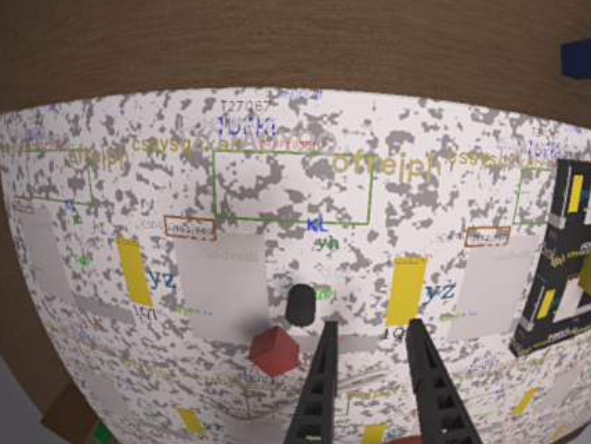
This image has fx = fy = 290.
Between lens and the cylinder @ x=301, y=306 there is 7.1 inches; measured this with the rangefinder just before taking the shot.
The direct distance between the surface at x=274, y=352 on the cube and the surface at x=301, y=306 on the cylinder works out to 1.8 inches.
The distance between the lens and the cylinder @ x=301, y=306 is 7.1 inches.
